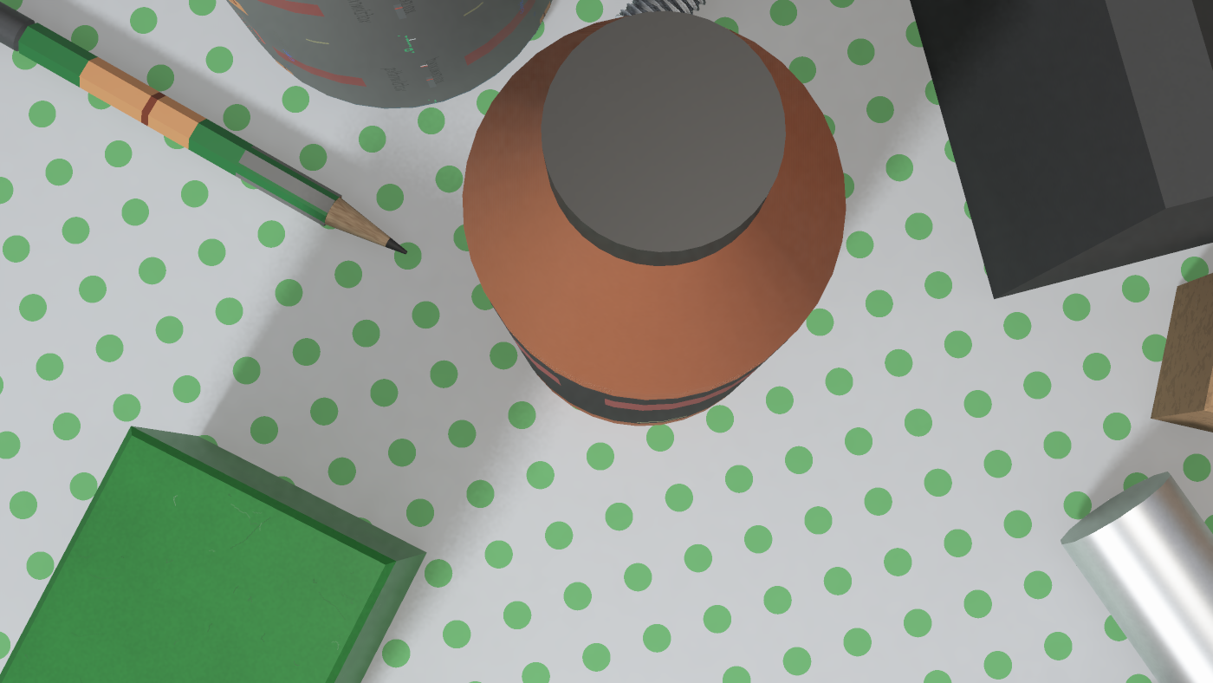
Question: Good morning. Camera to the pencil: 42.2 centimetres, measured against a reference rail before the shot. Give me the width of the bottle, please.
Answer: approximately 6.4 centimetres

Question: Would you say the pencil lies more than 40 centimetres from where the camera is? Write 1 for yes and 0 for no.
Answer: 1

